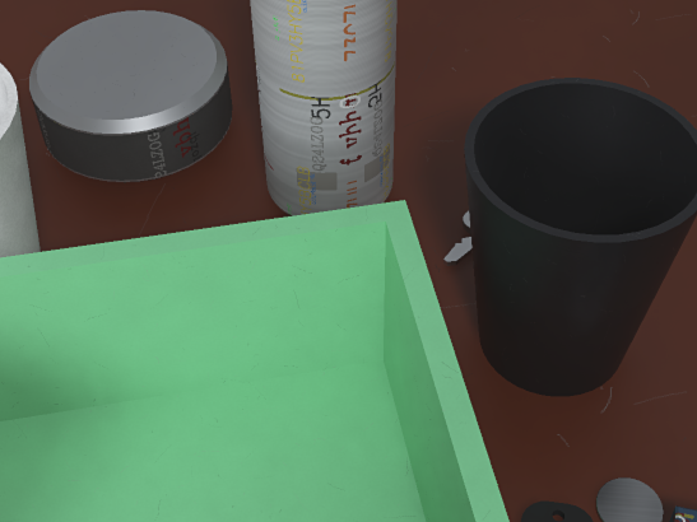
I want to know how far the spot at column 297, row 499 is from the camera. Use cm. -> ~35.5 centimetres
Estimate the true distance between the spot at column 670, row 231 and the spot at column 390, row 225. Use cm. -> ~8.4 centimetres
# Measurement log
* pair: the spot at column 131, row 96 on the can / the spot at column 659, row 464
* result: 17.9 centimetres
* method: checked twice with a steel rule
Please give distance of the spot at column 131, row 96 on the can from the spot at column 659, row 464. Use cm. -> 17.9 centimetres
